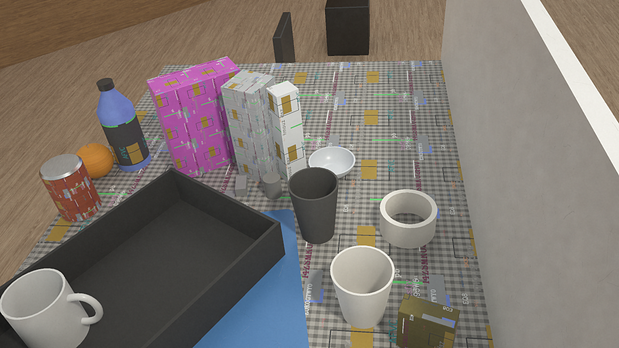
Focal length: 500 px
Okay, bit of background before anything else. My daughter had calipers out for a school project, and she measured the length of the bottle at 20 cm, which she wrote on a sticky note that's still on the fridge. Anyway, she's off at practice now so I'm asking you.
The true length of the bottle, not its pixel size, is 20 cm.
